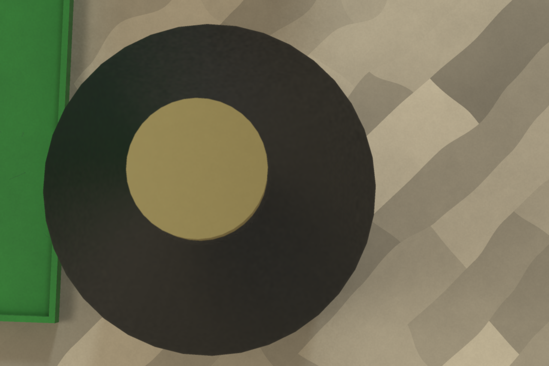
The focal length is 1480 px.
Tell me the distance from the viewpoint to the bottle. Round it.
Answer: 0.31 m
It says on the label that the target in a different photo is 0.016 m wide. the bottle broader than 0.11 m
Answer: no
